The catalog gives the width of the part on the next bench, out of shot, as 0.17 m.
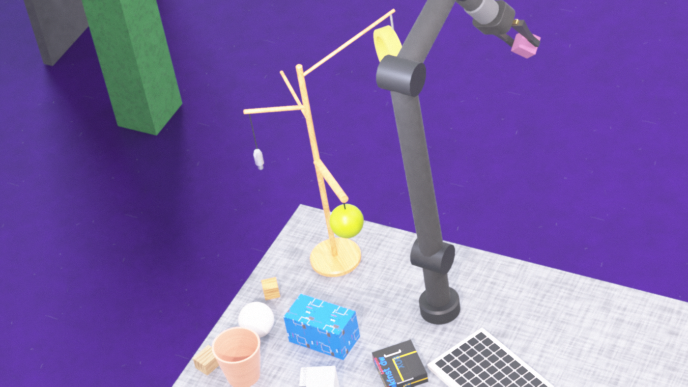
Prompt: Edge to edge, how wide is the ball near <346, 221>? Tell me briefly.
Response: Looks like 0.06 m.

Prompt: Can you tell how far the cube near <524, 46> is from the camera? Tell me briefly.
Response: Maybe 3.35 m.

